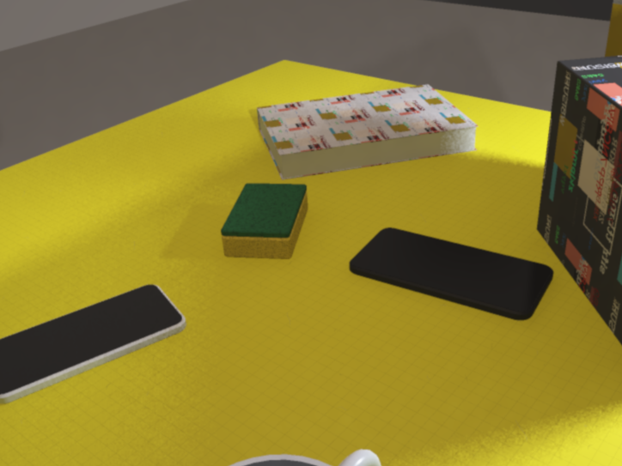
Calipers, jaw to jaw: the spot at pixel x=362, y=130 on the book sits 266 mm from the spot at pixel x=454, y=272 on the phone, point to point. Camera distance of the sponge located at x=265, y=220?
619 mm.

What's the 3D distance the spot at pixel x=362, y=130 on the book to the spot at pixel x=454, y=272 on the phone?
266 mm, going by the figure you gave.

